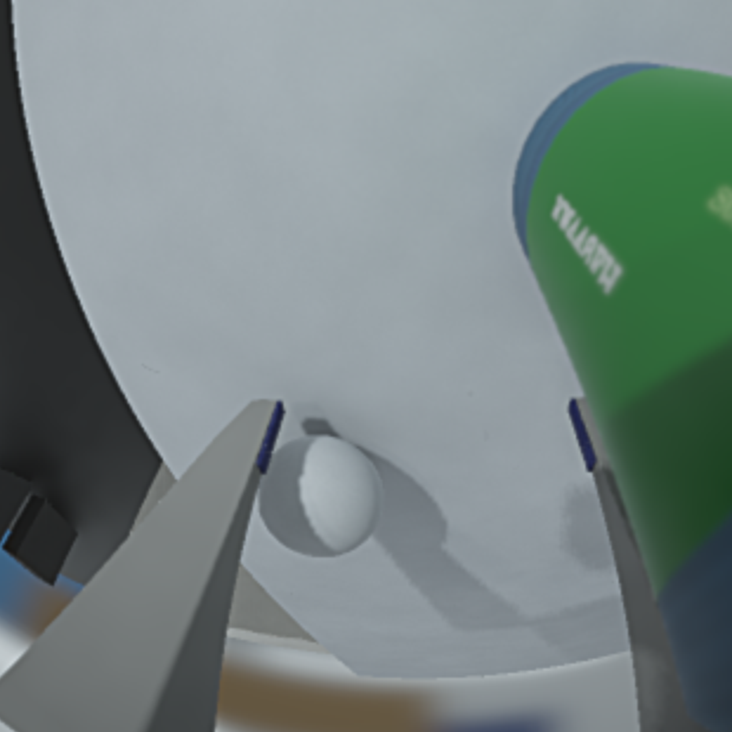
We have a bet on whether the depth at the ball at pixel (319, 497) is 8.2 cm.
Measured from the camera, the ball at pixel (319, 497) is 11.4 cm away.
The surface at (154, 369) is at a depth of 13.4 cm.
